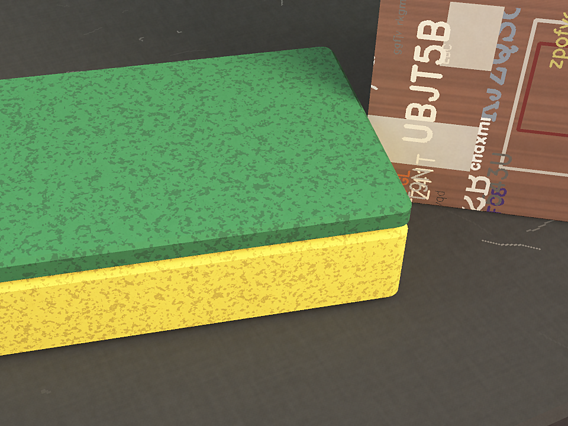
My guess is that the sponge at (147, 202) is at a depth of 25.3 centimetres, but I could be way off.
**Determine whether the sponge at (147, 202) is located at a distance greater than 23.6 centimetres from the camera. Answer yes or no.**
no

